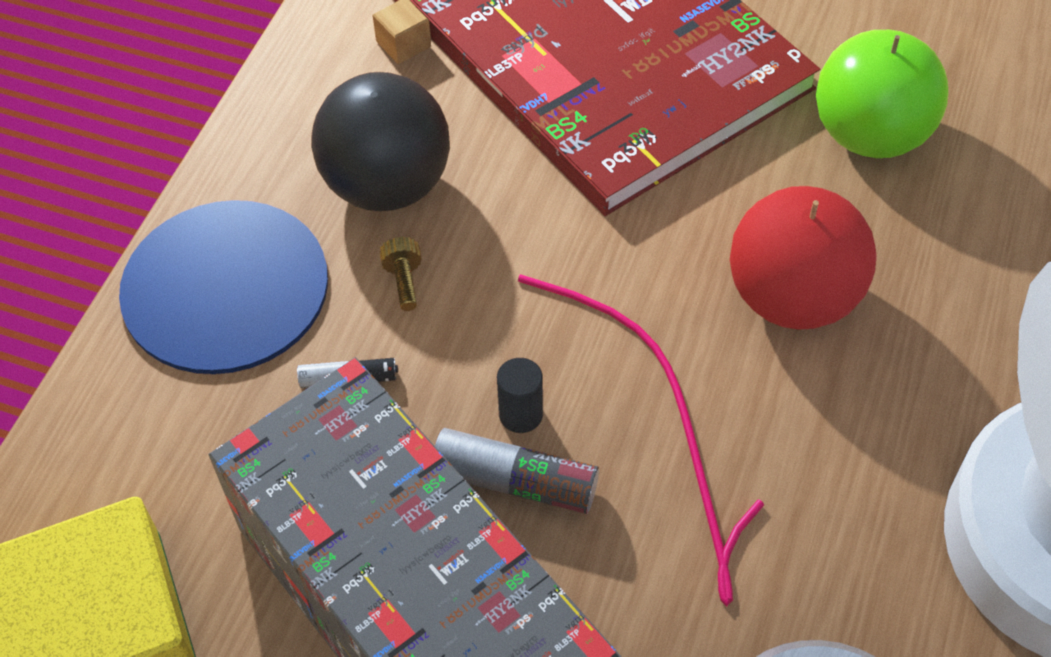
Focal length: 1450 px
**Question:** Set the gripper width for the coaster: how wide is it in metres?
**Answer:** 0.098 m

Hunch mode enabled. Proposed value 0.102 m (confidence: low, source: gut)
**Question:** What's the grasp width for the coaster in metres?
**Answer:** 0.098 m

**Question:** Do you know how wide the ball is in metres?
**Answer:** 0.065 m

